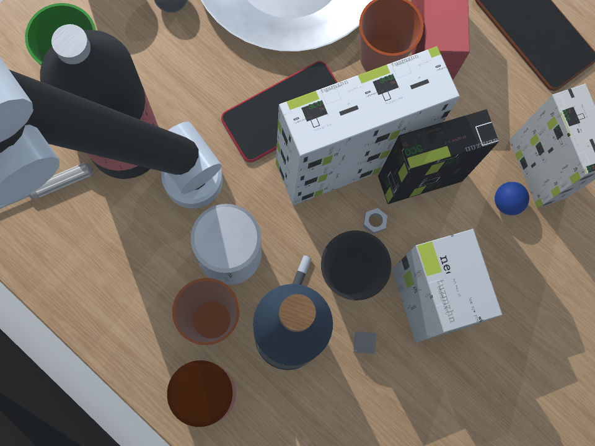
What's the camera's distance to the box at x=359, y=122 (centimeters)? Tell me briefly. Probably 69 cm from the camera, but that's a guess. It's 84 cm away.
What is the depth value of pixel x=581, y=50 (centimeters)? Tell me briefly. That's 110 cm.
